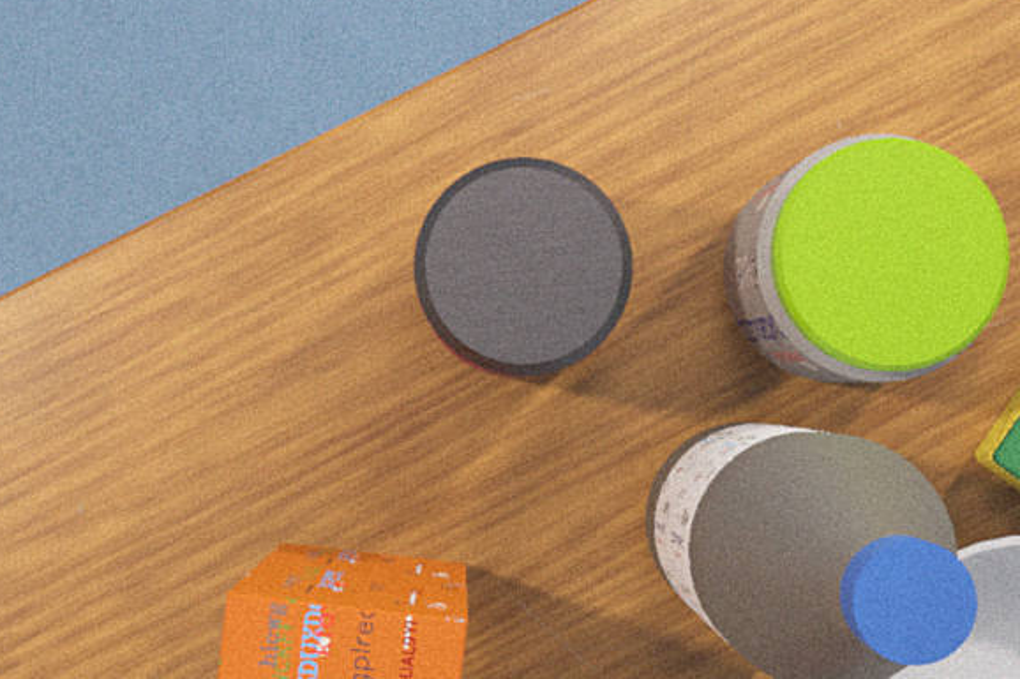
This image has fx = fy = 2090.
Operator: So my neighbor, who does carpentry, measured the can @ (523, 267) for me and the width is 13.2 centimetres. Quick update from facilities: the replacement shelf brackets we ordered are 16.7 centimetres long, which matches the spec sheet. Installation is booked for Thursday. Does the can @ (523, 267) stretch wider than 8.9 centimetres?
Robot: Yes.
